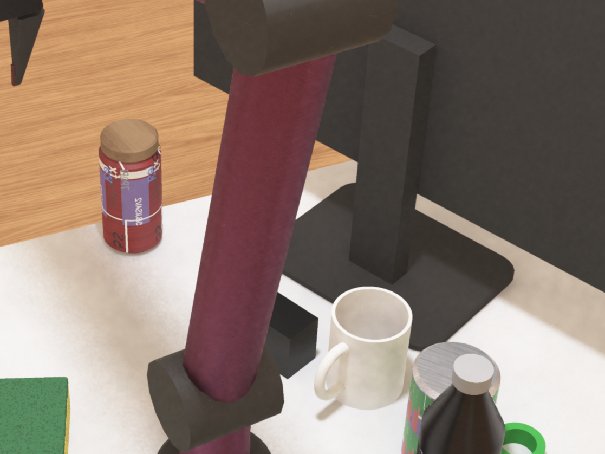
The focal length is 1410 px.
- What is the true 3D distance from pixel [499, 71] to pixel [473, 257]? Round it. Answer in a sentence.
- Pixel [499, 71] and pixel [473, 257] are 28 cm apart.
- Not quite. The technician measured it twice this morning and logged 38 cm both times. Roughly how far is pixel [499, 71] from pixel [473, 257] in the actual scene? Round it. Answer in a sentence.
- Between pixel [499, 71] and pixel [473, 257], the distance is 38 cm.
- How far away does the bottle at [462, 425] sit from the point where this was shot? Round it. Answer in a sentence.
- The bottle at [462, 425] is at a depth of 142 cm.
